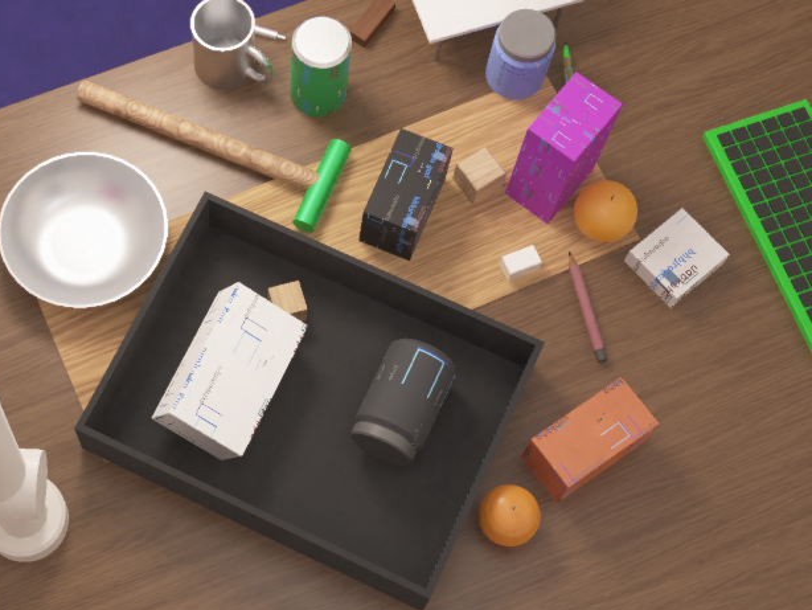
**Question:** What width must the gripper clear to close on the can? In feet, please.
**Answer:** 0.2ft

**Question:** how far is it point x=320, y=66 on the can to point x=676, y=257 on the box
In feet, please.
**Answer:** 1.5ft

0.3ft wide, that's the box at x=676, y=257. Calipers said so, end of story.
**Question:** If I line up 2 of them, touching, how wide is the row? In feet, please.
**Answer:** 0.6ft

